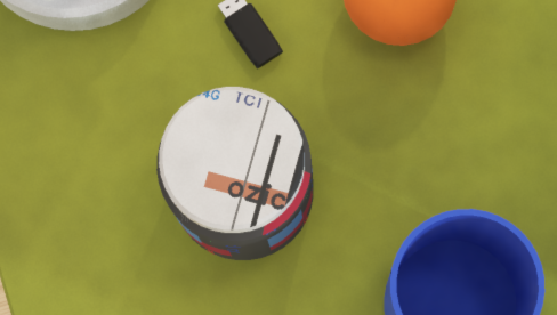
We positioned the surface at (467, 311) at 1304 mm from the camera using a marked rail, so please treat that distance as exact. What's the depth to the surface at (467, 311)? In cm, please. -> 130.4 centimetres.
